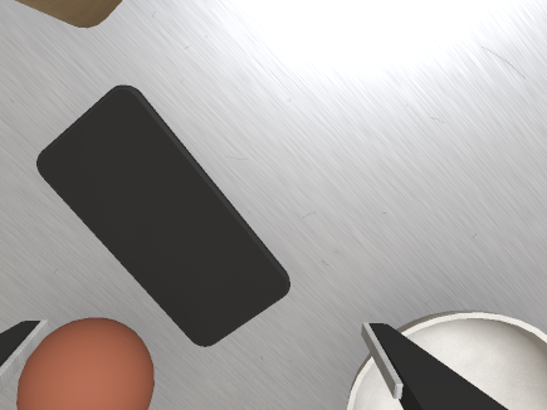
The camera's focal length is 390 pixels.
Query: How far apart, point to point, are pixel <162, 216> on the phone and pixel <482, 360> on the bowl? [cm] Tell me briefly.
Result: ~19.9 cm
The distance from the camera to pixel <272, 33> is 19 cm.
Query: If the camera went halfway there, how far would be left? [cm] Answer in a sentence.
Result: That would be 9.5 cm.
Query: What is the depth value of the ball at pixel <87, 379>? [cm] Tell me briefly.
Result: Depth: 16.8 cm.
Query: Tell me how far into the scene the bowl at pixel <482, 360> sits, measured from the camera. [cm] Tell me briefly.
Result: 24 cm.
